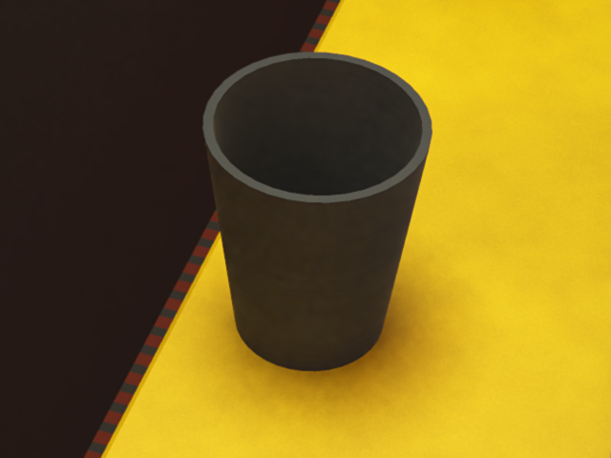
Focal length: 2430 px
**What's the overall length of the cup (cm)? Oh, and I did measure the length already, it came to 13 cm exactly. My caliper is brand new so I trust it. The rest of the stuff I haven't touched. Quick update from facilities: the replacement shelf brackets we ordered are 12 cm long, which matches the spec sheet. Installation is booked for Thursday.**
13 cm.

